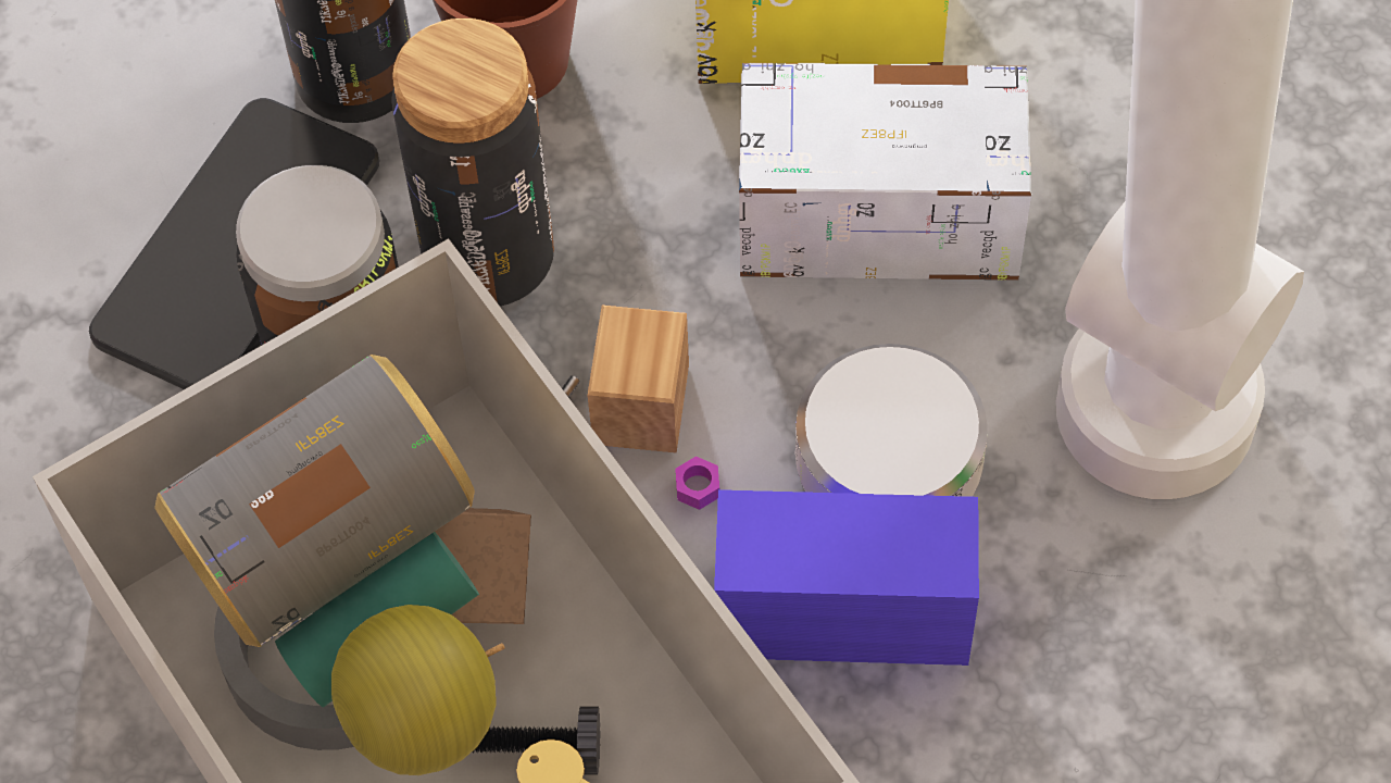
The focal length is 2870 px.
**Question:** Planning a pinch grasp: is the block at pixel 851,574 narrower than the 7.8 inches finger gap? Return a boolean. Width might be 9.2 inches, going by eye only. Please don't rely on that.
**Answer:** True.

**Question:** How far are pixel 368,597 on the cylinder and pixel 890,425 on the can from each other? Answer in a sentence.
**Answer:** I get 10 inches.

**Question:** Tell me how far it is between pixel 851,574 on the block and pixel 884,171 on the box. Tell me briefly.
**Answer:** About 7.8 inches, straight-line.

